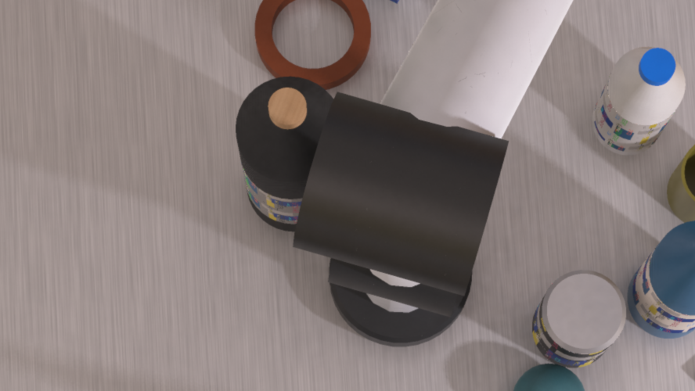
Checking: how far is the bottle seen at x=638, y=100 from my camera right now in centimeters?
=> 195 cm
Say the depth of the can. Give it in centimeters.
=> 197 cm
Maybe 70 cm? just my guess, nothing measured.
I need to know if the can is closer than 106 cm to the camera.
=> nope
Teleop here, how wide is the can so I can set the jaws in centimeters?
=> 7 cm
